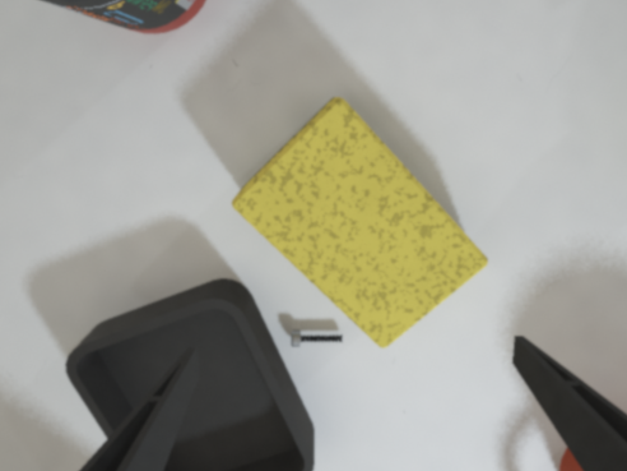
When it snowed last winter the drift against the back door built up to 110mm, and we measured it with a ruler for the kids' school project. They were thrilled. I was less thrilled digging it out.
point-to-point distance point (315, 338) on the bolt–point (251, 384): 50mm.
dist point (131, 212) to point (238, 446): 157mm.
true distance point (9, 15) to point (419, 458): 333mm.
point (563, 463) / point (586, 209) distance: 167mm.
